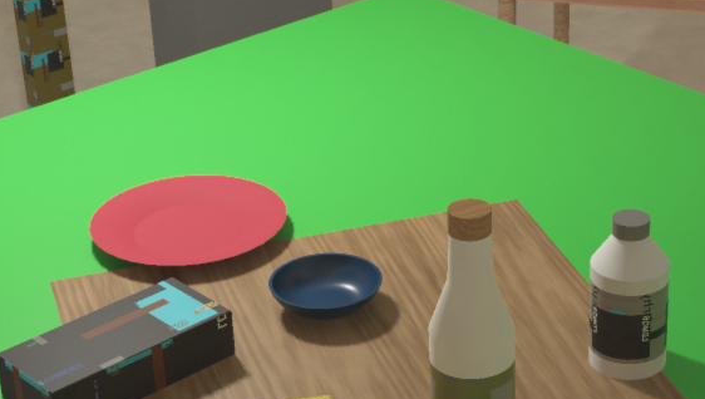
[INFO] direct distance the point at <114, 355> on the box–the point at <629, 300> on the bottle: 41 cm
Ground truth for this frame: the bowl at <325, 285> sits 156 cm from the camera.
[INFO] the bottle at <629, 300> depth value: 138 cm
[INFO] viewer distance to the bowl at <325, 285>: 156 cm
